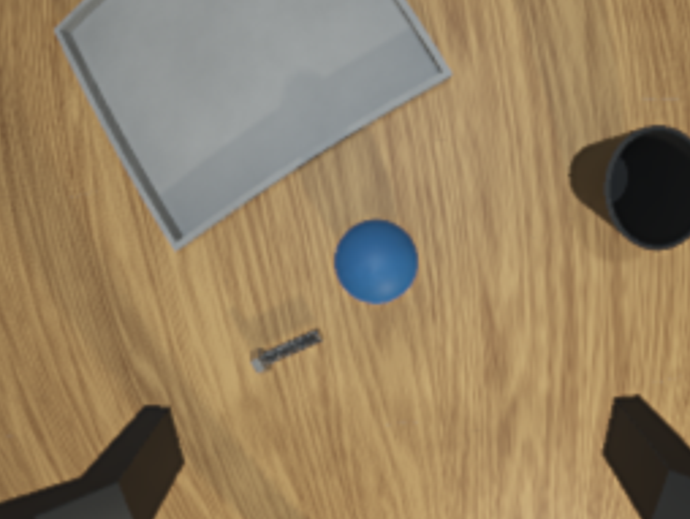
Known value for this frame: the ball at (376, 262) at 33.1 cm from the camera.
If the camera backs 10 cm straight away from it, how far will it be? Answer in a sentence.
That comes to 43.1 cm.
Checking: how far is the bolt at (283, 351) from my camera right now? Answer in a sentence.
That's 40.7 cm.
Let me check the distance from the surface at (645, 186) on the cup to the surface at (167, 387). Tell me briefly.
46.2 cm
